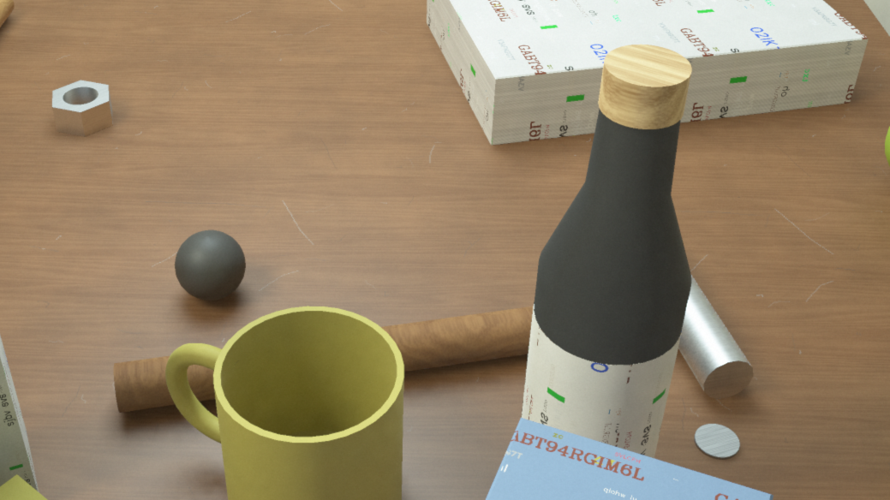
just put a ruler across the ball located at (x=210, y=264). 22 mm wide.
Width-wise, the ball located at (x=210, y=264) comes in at 22 mm.
